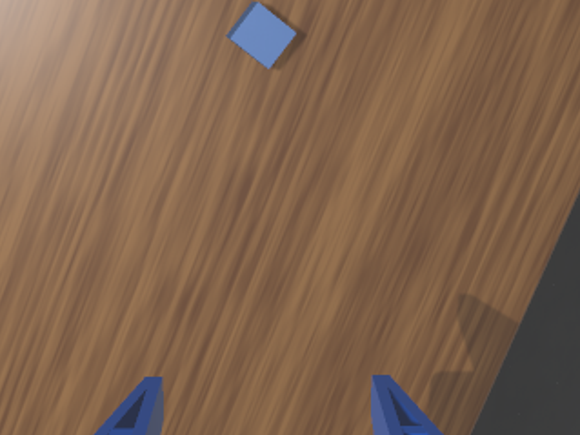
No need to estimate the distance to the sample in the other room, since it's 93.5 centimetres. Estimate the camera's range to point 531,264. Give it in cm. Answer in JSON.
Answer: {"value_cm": 44.1}
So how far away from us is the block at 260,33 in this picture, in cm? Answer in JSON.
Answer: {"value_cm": 37.4}
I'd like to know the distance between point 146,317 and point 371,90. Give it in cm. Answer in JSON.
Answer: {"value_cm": 14.4}
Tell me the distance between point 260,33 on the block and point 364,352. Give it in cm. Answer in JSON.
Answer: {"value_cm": 16.1}
